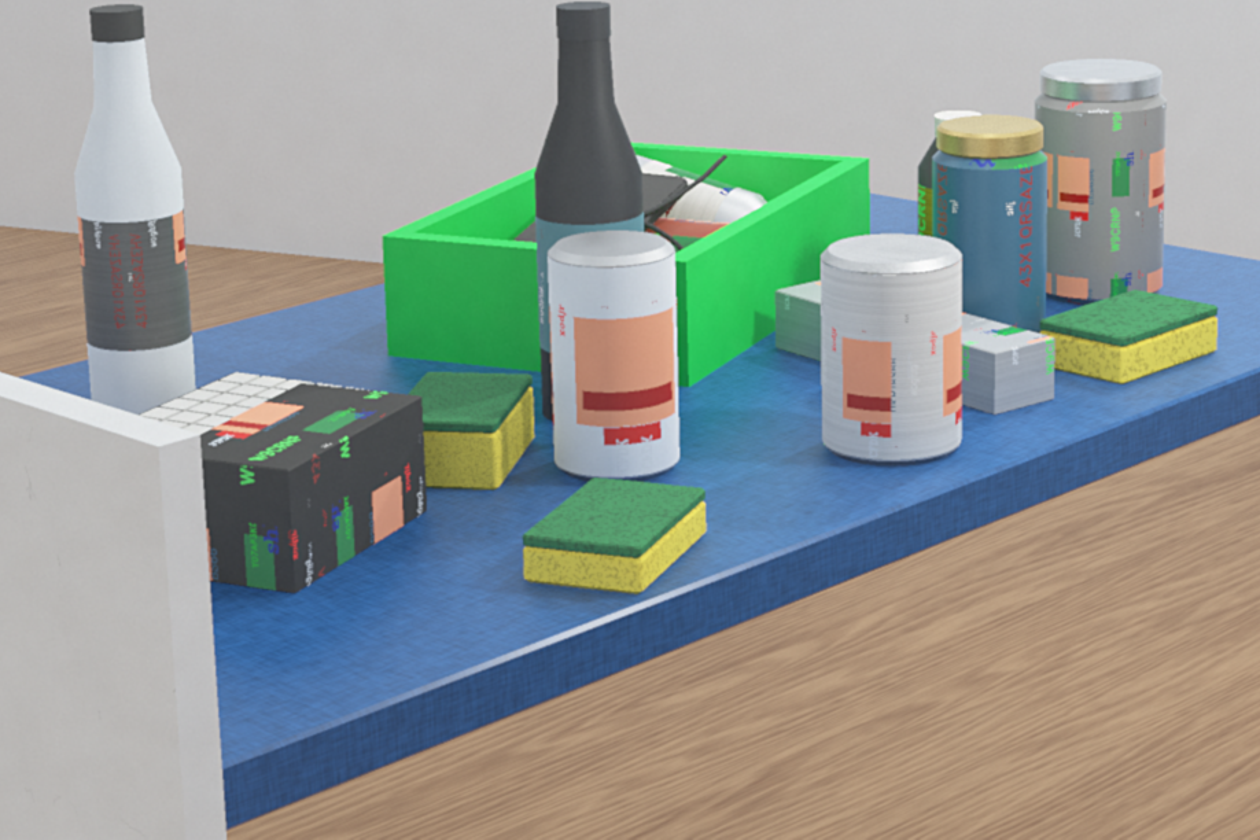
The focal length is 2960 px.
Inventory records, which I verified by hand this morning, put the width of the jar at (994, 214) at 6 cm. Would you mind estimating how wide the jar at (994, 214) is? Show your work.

Actual size = 6.0 cm (given)
So the width is 6.0 cm.
